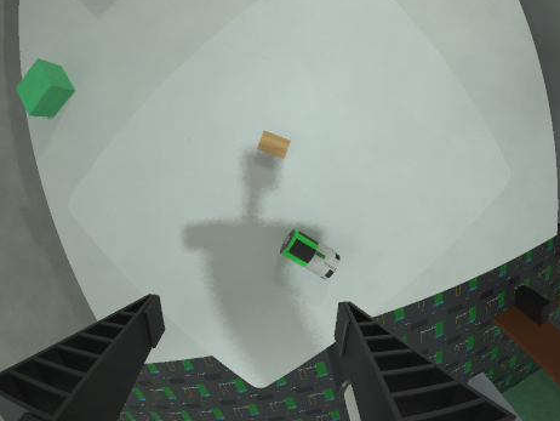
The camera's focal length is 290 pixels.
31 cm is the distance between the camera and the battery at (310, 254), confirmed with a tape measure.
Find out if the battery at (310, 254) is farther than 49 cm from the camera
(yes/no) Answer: no
